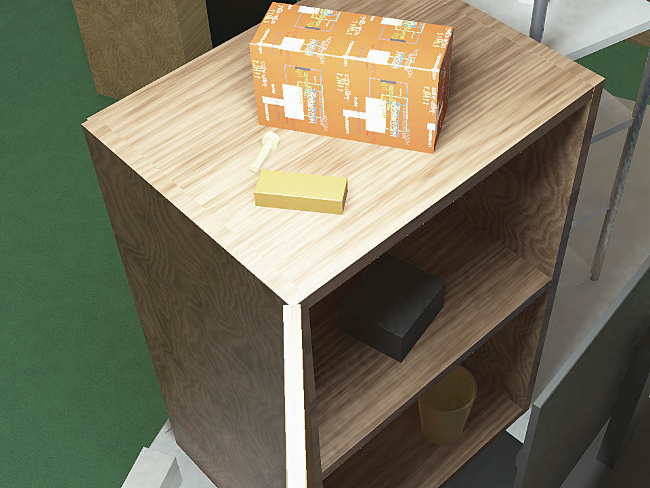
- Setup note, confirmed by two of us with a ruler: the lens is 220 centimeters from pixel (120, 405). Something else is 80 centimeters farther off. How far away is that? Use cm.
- That would be 300 centimeters.
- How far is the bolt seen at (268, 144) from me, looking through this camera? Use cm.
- 80.3 centimeters from the camera.
